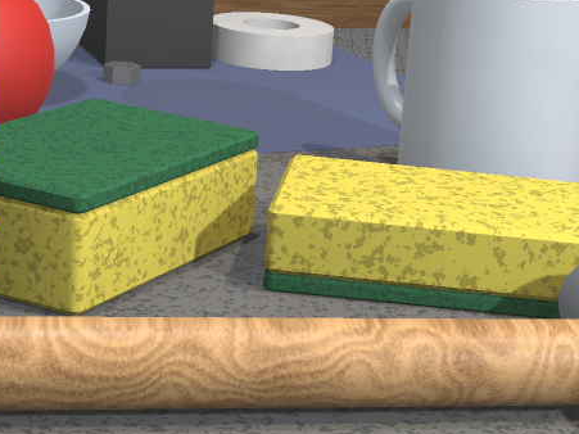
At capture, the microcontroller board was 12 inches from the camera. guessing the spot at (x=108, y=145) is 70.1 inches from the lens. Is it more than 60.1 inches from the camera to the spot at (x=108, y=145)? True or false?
false
